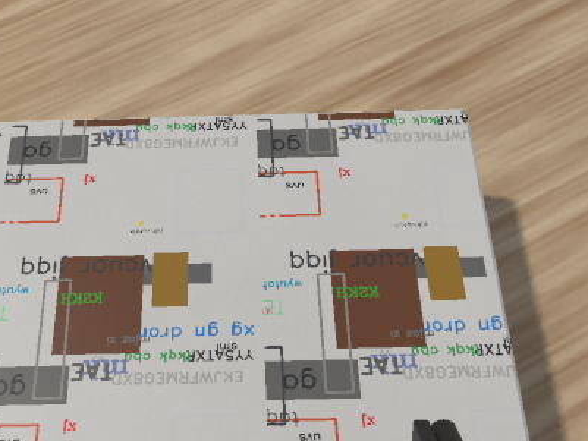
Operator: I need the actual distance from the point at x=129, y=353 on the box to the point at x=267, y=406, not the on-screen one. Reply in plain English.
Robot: Around 0.028 m.
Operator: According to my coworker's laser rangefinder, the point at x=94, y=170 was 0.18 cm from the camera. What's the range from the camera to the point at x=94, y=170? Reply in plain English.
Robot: 0.18 cm can't be right. It looks like about 0.179 m.
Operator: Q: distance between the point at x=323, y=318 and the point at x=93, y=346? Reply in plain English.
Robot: 0.044 m or so.
